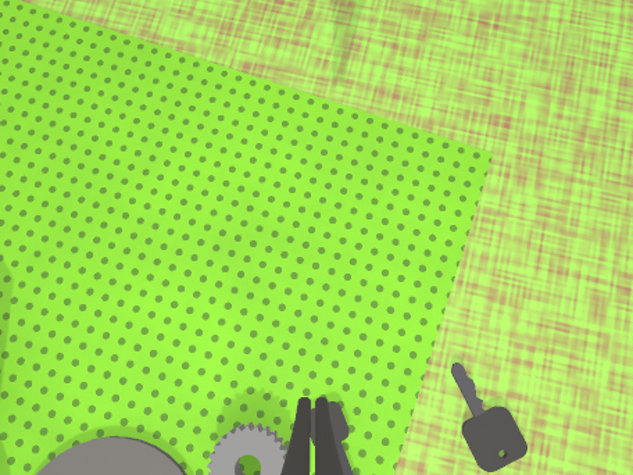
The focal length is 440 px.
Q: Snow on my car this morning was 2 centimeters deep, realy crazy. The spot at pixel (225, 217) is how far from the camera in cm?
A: 24.7cm
